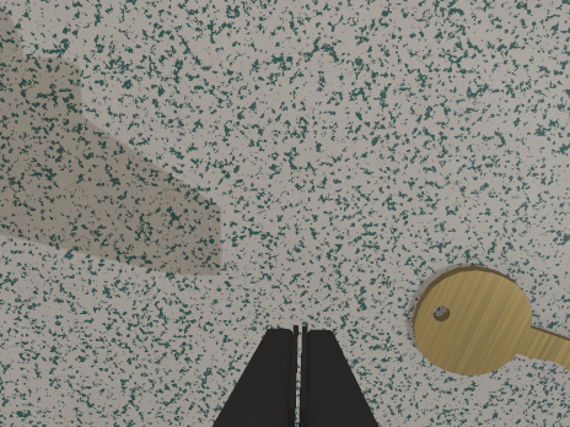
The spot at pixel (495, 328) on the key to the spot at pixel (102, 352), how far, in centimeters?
about 9.5 cm
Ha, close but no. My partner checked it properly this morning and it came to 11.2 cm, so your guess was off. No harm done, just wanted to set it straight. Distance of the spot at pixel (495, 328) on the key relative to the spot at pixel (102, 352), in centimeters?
11.2 cm
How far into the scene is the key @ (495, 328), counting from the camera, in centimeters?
about 18.7 cm
